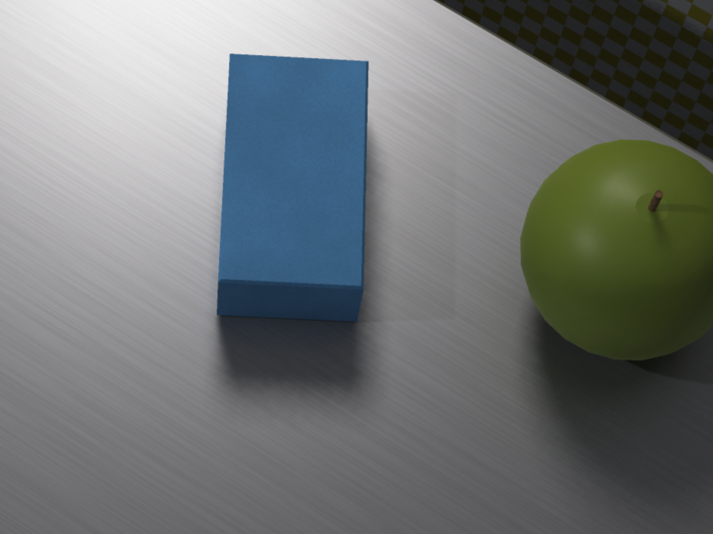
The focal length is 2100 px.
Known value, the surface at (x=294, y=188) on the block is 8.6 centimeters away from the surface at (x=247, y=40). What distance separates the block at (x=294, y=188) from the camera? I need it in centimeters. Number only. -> 74.6
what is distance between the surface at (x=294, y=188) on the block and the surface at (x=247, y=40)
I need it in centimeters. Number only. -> 8.6
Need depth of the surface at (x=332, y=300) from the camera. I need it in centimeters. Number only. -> 74.3
